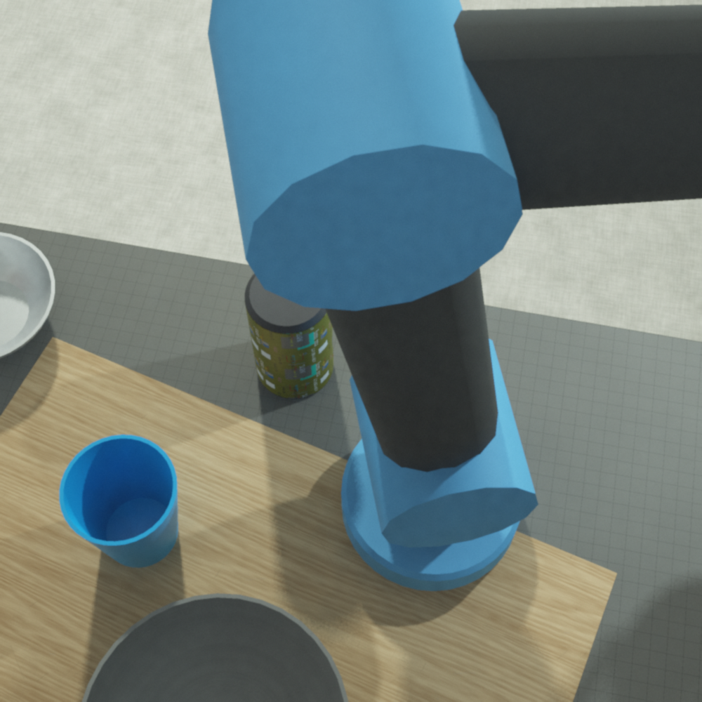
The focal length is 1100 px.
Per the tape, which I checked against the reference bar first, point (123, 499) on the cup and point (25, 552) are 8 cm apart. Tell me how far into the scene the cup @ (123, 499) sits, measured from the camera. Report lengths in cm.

The depth is 82 cm.

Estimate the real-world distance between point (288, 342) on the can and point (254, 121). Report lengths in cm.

Straight line: 41 cm.

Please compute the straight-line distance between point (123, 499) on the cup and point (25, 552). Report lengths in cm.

8 cm

